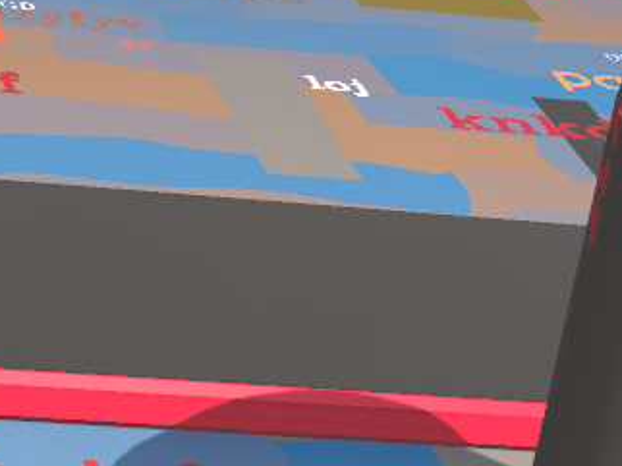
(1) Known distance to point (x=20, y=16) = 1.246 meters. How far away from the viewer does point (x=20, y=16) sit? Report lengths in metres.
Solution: 1.246
